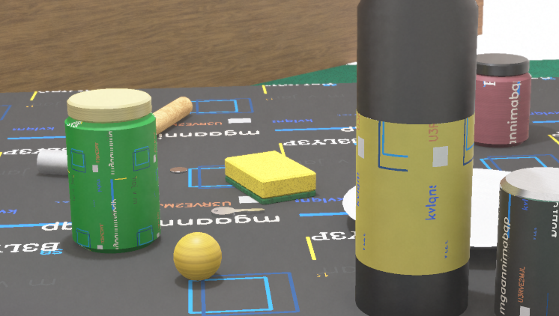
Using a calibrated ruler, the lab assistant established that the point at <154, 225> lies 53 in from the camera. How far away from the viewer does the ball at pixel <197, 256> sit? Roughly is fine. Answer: Depth: 48 in.
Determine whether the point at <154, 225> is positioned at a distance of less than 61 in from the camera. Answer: yep
